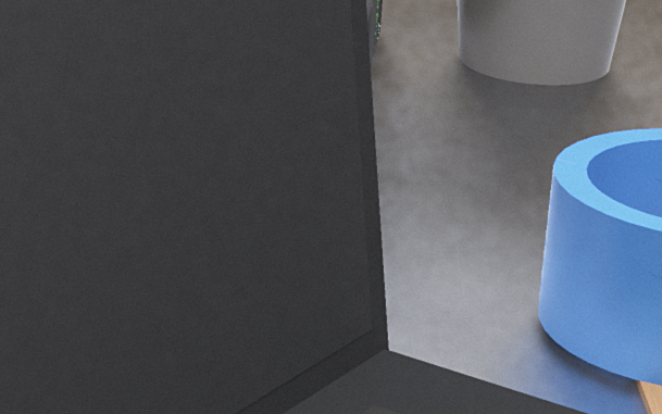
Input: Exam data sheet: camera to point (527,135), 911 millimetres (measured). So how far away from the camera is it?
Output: 911 millimetres
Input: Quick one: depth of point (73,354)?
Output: 559 millimetres
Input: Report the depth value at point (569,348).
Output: 721 millimetres
